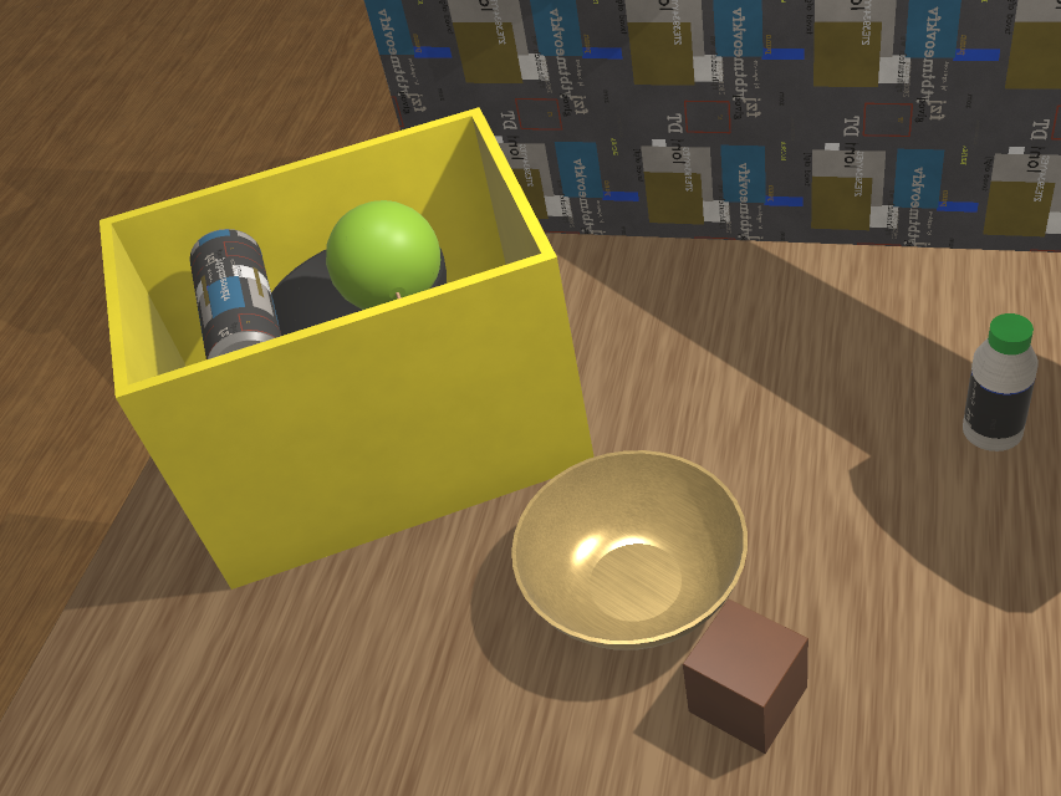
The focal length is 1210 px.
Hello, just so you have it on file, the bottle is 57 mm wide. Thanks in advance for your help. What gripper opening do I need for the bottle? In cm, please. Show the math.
True size = 5.7 cm (from the question)
So the width is 5.7 cm.
